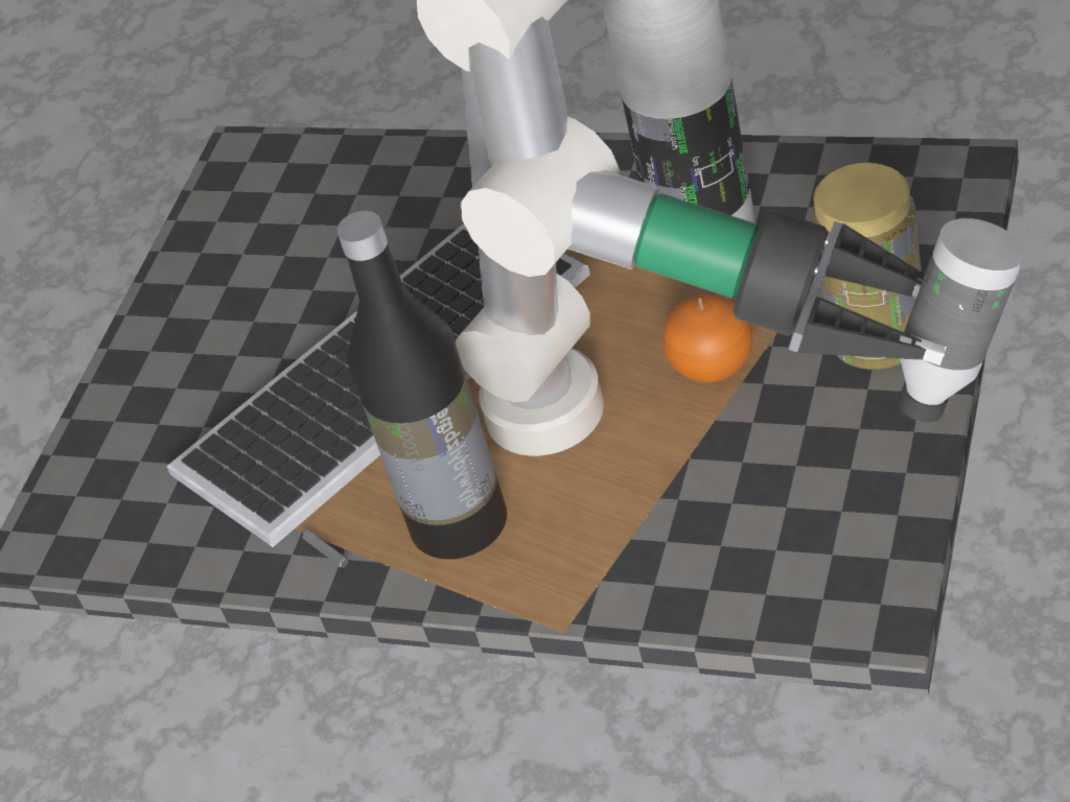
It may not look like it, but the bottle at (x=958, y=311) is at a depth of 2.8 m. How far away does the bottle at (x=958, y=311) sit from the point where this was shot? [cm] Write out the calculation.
Depth ~ 280.0 cm, as given
Answer: 280.0 cm
